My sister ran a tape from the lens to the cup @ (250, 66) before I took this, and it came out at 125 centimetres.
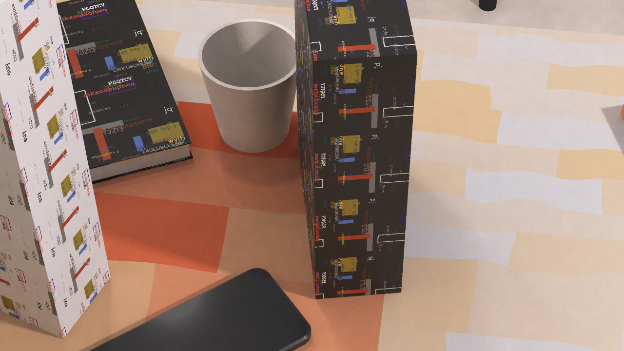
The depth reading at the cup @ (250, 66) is 125 centimetres.
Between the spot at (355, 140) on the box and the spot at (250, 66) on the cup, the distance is 29.3 centimetres.
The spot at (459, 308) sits 111.7 centimetres from the camera.
